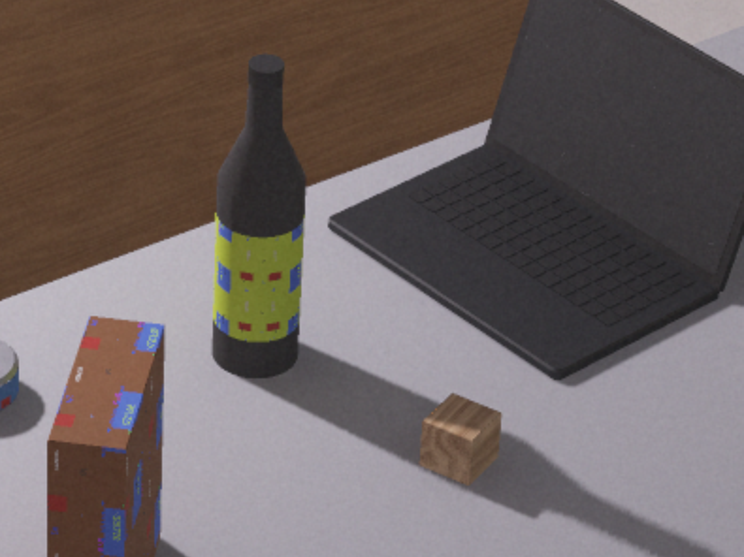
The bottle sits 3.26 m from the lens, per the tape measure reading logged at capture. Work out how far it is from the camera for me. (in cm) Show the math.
Depth = 326.0 cm (given)
Answer: 326.0 cm
